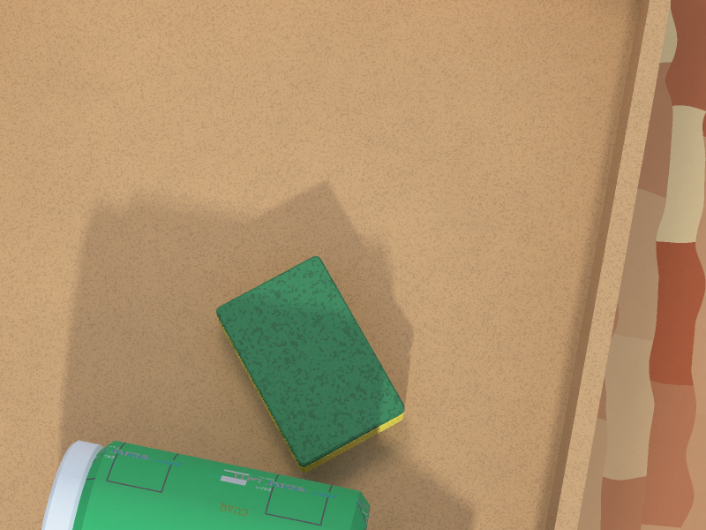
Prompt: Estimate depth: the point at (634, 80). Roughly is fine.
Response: 102 cm

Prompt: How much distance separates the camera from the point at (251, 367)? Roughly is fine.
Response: 103 cm

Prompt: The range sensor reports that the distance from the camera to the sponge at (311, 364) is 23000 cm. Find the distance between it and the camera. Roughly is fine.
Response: 23000 cm can't be right. It looks like about 103 cm.

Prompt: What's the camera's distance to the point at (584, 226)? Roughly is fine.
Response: 107 cm

